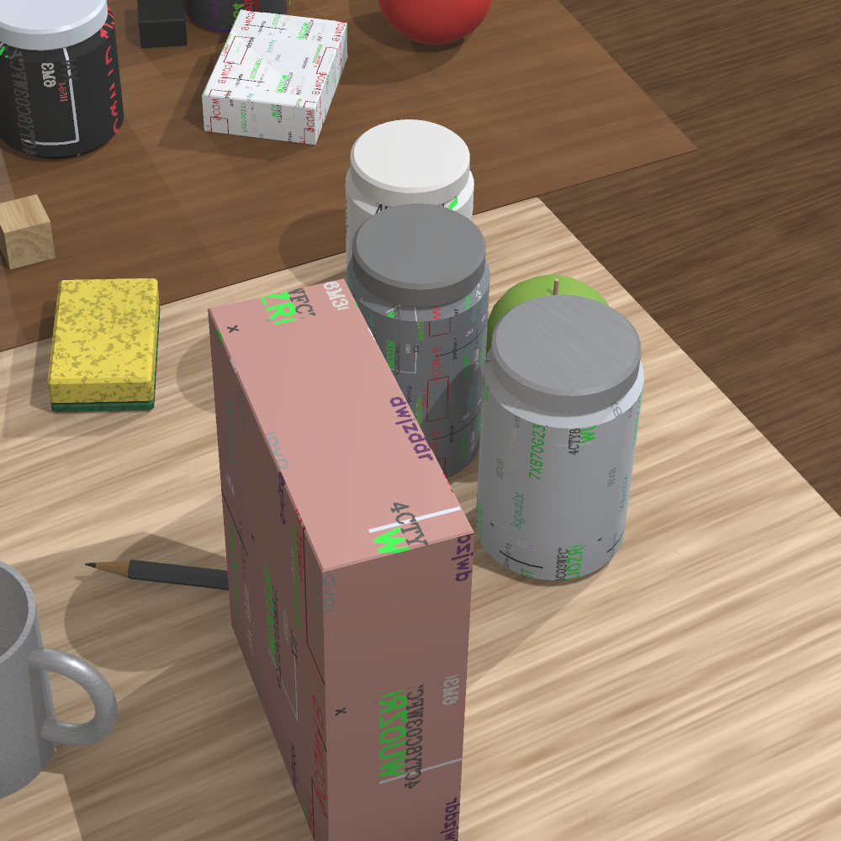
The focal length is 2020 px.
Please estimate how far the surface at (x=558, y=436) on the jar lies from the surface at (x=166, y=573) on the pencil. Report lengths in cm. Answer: ~21.3 cm
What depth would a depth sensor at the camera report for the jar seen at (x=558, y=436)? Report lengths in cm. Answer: ~94.4 cm
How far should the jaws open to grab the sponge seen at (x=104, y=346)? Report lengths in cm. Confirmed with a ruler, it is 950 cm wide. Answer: That 950 cm doesn't fit this picture. I'd estimate 5.8 cm.
